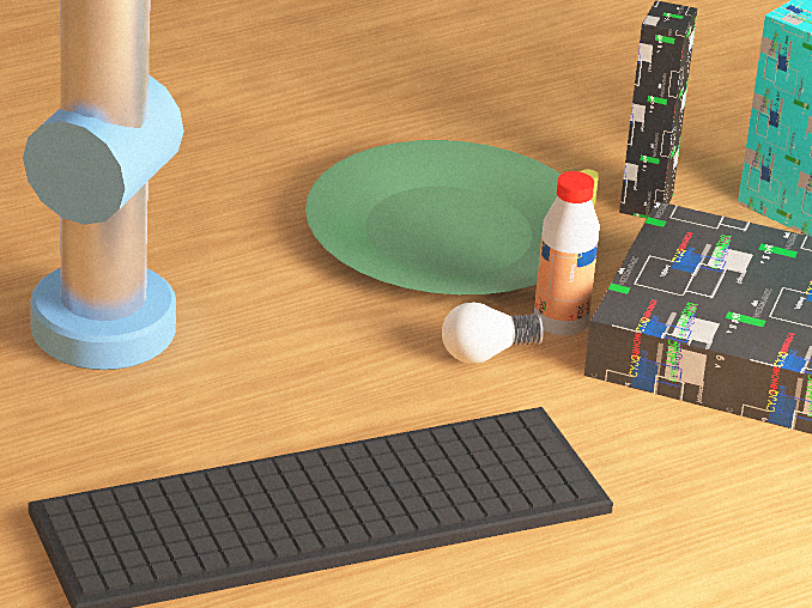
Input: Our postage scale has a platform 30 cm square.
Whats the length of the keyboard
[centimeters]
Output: 43
